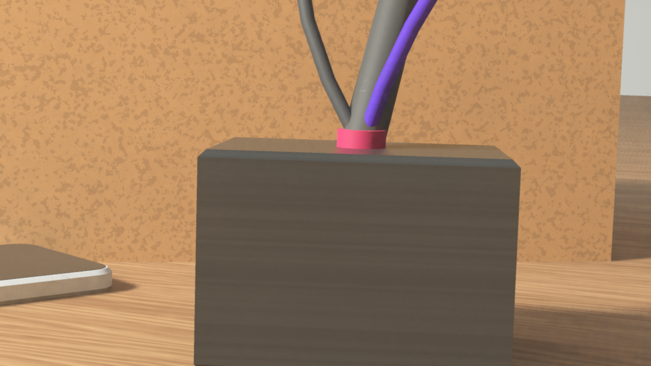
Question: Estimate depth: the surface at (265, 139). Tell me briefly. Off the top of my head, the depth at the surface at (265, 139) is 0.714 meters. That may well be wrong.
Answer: The surface at (265, 139) sits about 0.342 meters away.

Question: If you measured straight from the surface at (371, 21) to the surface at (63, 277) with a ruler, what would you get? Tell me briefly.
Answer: Roughly 0.168 meters in a straight line.

